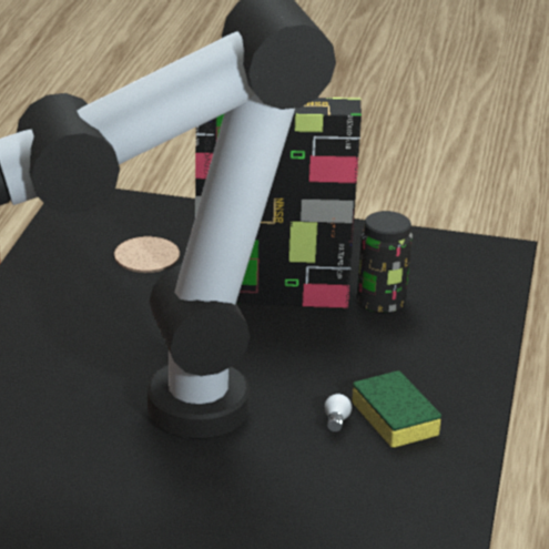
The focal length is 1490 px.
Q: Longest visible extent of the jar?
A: 0.13 metres
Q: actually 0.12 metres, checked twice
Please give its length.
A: 0.12 metres
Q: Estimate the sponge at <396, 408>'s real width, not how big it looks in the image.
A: 0.09 metres
